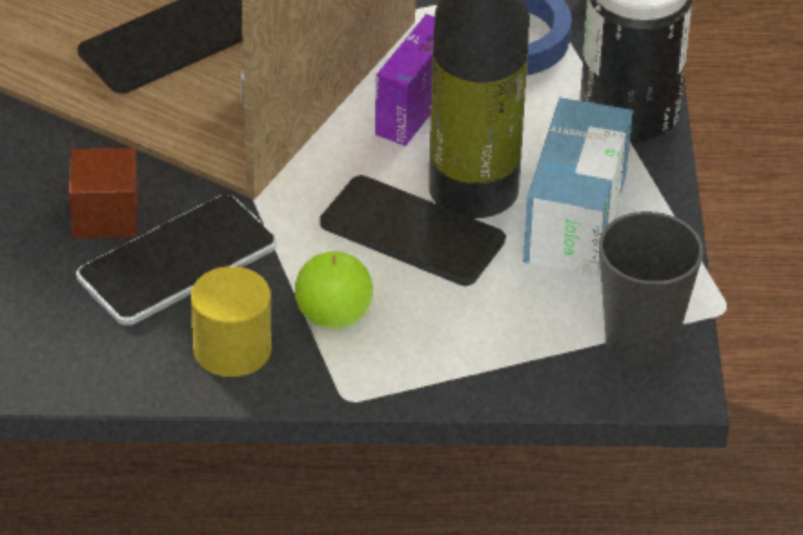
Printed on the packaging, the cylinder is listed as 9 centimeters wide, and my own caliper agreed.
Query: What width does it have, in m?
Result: 0.09
